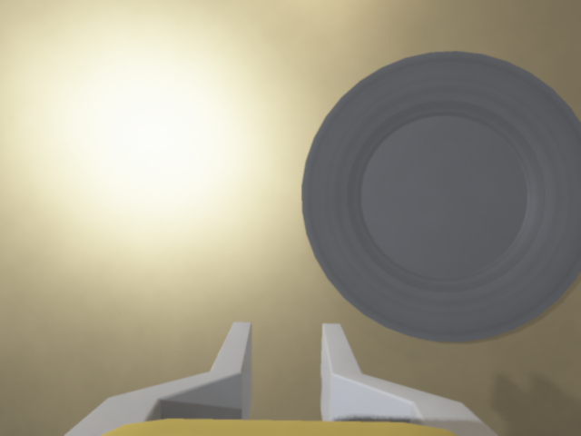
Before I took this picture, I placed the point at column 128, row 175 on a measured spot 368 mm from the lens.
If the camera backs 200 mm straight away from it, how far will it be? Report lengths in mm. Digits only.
568
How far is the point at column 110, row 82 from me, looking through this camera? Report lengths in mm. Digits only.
372
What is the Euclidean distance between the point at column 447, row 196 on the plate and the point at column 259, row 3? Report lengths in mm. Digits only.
223
